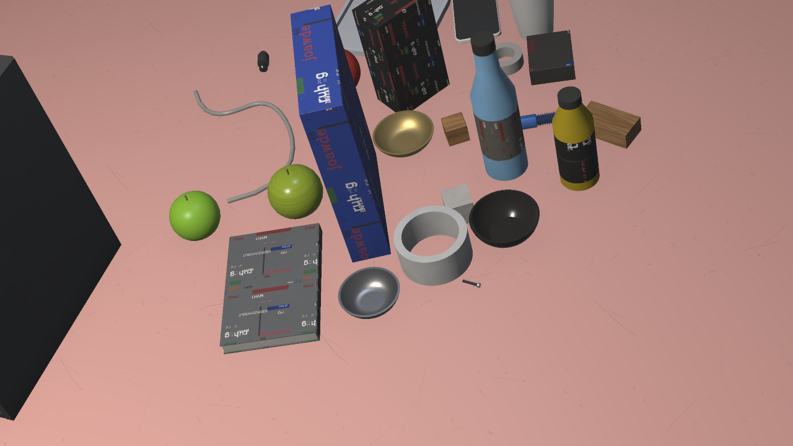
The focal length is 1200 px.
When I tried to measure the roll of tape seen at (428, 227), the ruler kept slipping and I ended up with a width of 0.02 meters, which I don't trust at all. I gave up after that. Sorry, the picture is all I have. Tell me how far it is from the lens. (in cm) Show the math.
True span ≈ 9.4 cm
Edge pixels: (398, 254), (469, 236)
Span in the image = √((469 - 398)² + (254 - 236)²) = 73 px
Distance = focal length · true span / span in the image = 1200 · 9.4 / 73 = 154.5 cm
